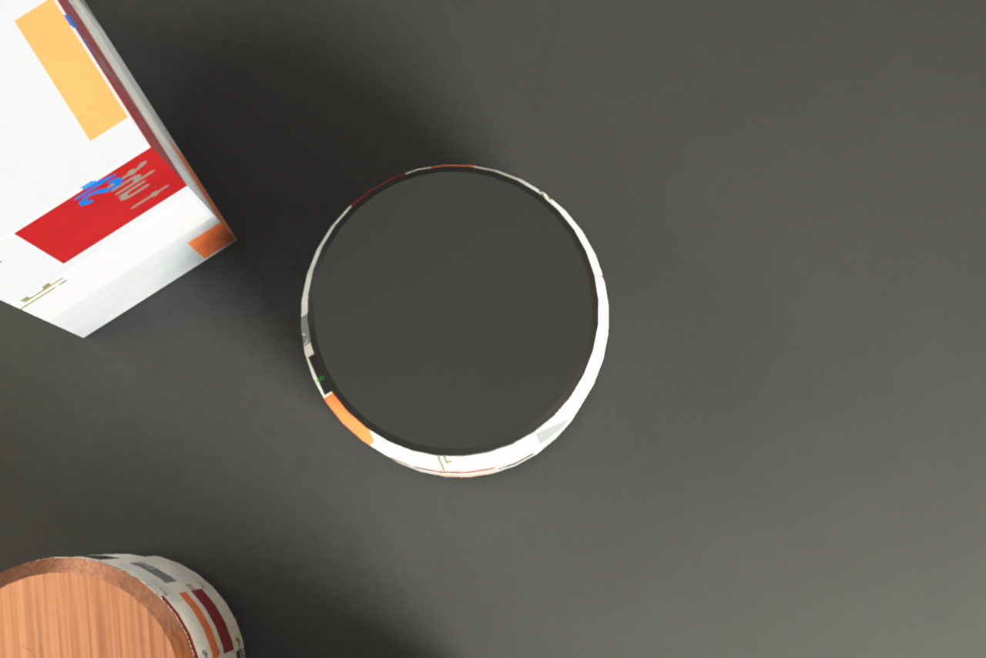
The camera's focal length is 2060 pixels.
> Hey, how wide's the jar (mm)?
87
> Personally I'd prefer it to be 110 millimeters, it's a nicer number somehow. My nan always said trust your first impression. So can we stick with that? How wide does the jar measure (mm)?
87
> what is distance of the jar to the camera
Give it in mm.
574
